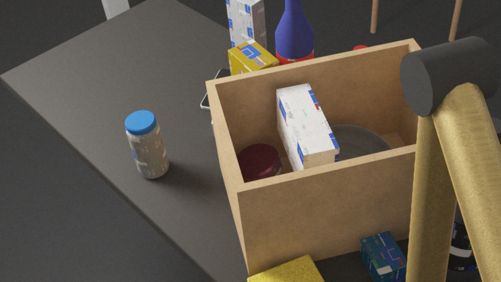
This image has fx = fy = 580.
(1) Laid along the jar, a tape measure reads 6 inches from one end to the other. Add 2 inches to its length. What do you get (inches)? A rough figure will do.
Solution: 8 inches
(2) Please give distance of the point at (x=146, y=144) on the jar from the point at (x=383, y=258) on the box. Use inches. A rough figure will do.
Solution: around 20 inches
